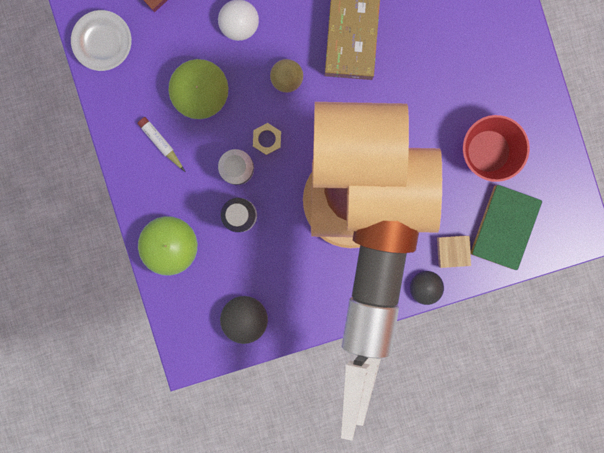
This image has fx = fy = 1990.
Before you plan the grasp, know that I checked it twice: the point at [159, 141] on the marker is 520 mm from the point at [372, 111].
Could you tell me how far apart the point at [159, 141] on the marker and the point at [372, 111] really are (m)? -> 0.52 m.
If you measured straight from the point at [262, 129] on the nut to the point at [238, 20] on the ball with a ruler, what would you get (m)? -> 0.16 m.
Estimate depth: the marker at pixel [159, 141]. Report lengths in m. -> 2.8 m.
